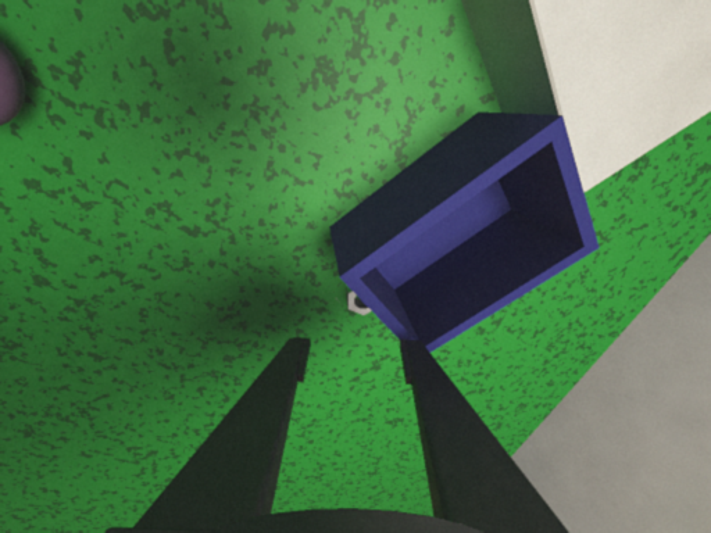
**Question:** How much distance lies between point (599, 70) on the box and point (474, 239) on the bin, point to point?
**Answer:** Approximately 8.7 cm.

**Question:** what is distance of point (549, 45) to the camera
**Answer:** Approximately 9.8 cm.

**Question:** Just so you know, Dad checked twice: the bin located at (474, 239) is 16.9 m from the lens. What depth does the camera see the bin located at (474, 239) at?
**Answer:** I think there's been a mix-up: it looks like 16.9 cm, not 16.9 m.

